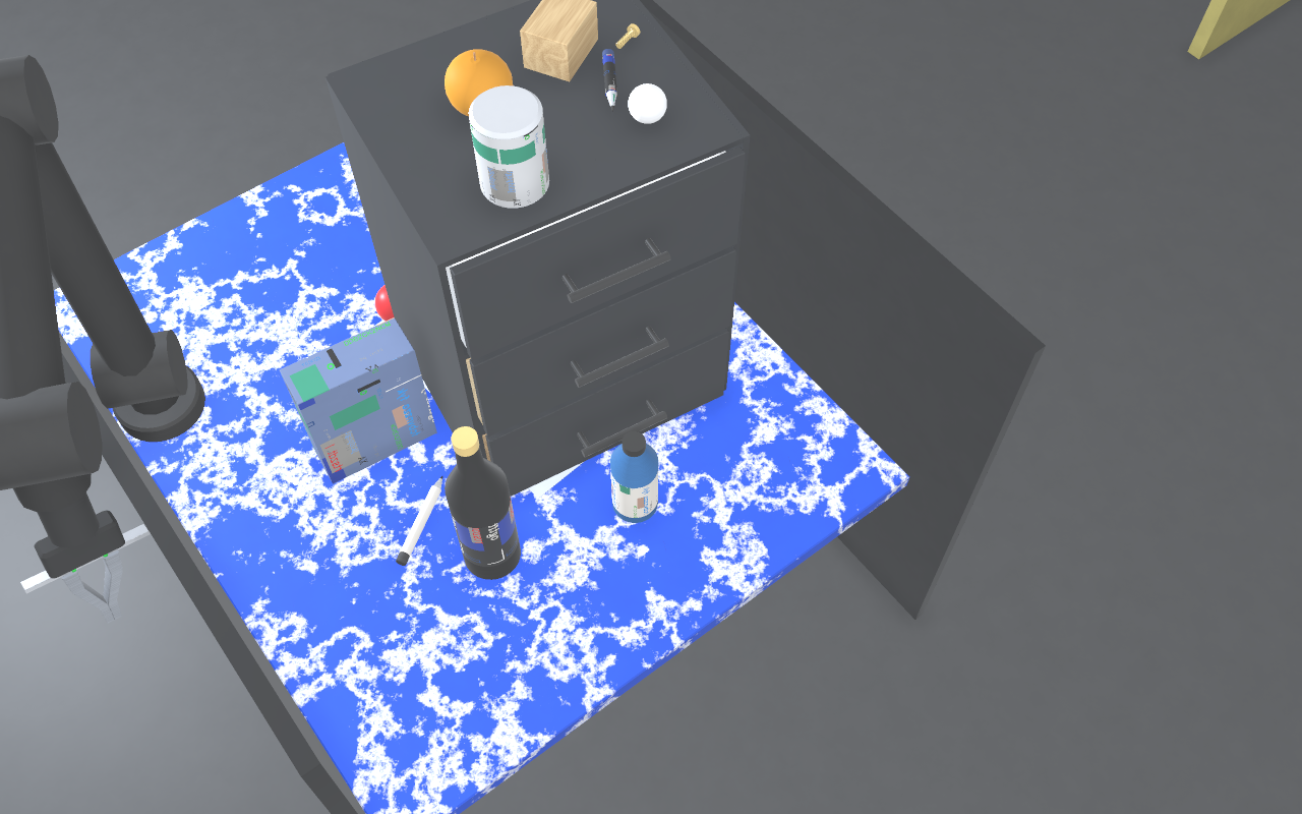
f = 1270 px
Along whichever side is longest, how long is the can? 12 cm.
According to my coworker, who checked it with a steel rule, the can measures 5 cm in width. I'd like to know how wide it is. 5 cm.
